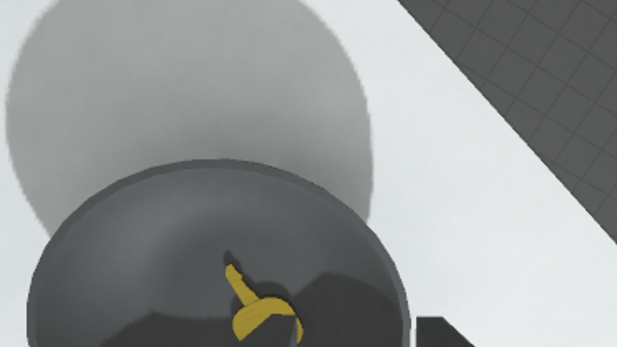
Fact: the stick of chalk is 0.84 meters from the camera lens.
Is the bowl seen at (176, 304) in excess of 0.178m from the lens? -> Yes
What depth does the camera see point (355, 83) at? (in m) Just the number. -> 0.201
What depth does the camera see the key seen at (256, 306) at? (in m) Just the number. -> 0.223
